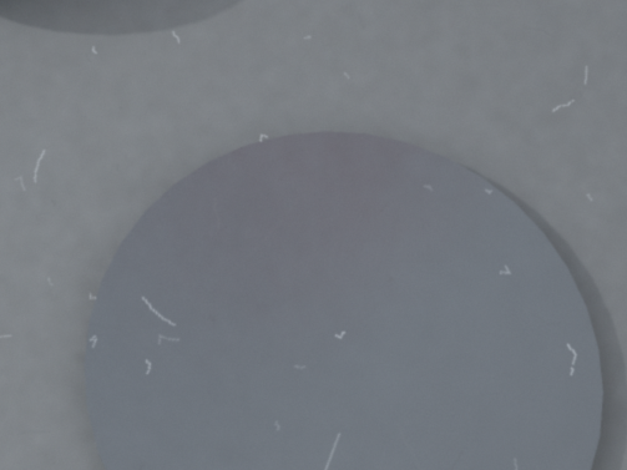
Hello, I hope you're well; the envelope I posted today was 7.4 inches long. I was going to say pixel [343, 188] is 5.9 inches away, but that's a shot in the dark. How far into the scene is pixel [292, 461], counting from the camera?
7.8 inches.
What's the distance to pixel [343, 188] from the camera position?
8.7 inches.
